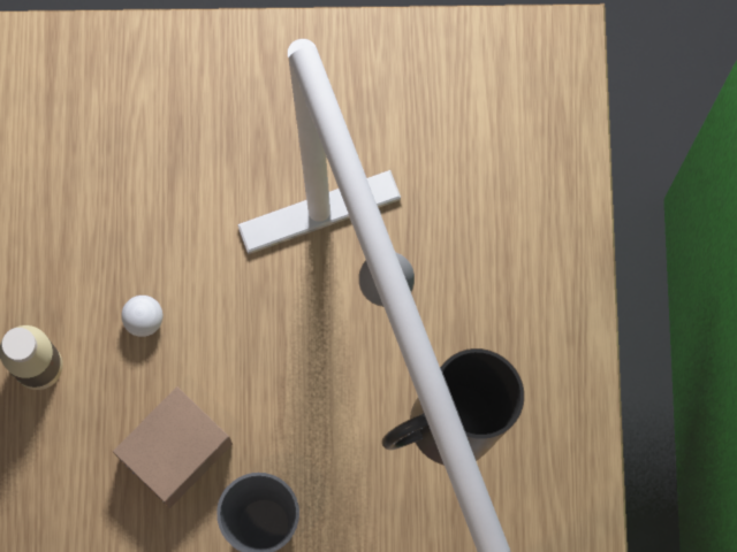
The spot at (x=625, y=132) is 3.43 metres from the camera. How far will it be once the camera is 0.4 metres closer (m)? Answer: 3.03 metres
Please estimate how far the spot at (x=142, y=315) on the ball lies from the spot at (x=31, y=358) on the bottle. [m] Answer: 0.15 metres
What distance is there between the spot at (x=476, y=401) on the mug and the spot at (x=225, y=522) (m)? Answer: 0.43 metres
